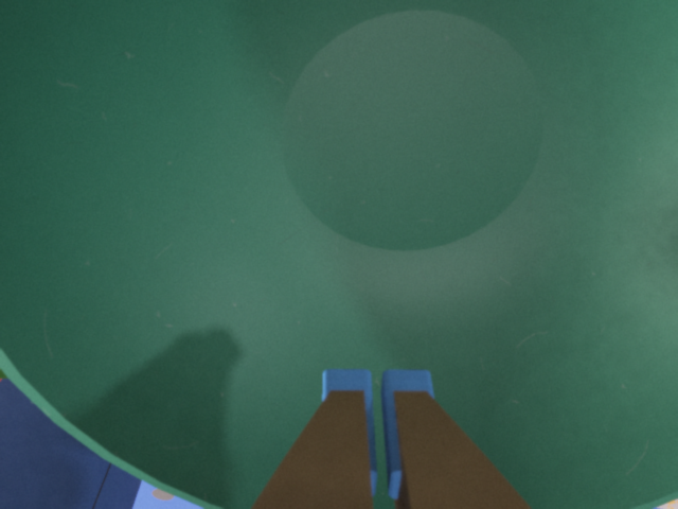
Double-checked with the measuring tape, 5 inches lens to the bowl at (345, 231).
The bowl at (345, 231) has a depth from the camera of 5 inches.
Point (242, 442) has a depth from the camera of 4.6 inches.
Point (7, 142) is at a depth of 3 inches.
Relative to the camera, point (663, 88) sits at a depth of 3.8 inches.
